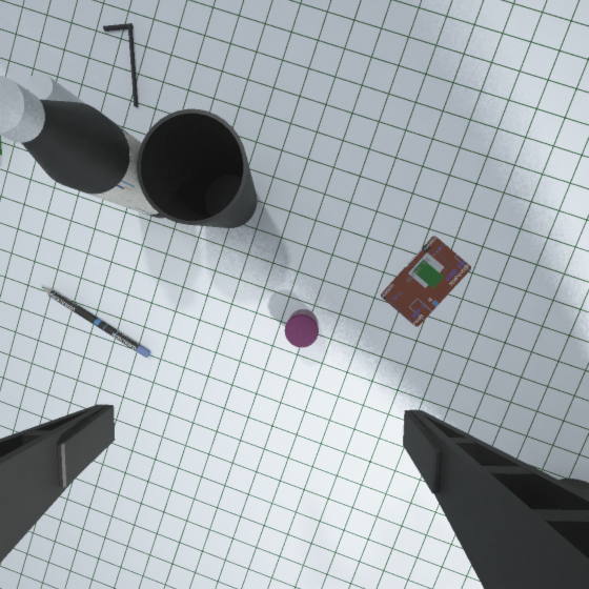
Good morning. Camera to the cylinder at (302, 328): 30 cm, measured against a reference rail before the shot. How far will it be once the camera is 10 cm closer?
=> 20 cm
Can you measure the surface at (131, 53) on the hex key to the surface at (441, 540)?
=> 62.8 cm
